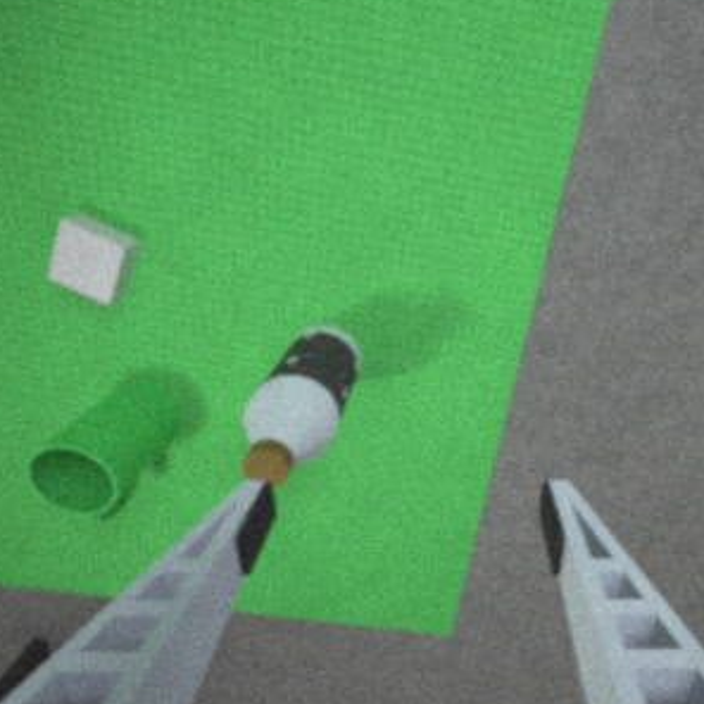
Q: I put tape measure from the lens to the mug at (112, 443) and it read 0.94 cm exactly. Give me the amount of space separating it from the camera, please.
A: About 48 cm, going by the photo. Is 0.94 cm a typo?
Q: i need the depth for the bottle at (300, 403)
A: 38 cm.
